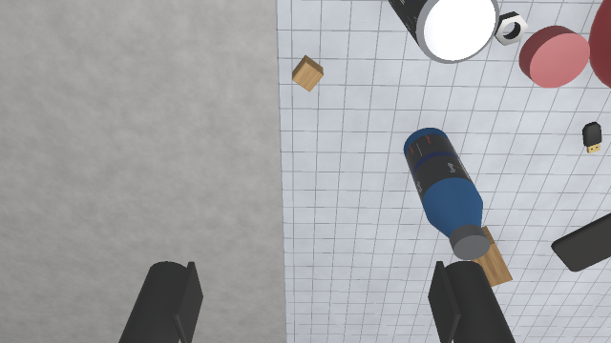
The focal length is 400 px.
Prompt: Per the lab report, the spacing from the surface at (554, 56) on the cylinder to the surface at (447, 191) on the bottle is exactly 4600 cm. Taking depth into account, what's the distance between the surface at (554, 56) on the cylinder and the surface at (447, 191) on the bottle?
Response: Roughly 16.8 cm. The 4600 cm figure must have the wrong number or unit.

